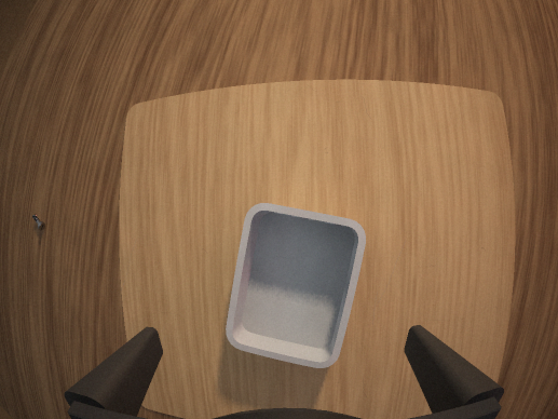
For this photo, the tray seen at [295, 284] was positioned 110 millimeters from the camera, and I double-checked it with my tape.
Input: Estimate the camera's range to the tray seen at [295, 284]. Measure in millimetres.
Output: 110 millimeters
